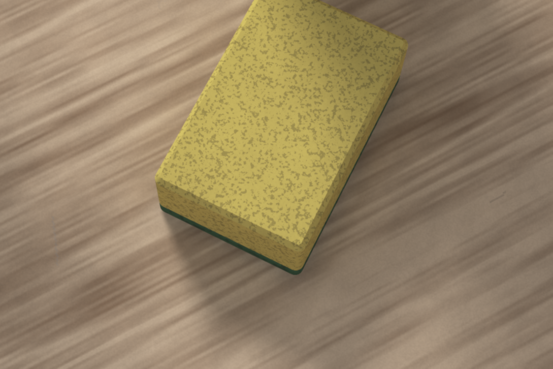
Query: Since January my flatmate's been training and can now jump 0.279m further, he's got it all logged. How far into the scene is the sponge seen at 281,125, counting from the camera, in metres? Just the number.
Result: 0.518
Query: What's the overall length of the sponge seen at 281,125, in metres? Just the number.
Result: 0.102
